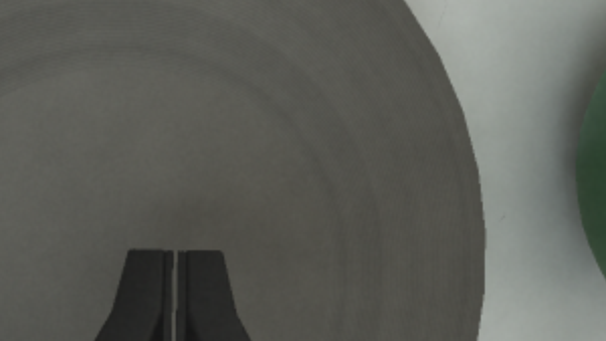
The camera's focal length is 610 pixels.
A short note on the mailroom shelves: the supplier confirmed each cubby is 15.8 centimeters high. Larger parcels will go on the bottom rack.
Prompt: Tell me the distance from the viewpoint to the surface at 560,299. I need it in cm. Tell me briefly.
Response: 26.5 centimeters or so.

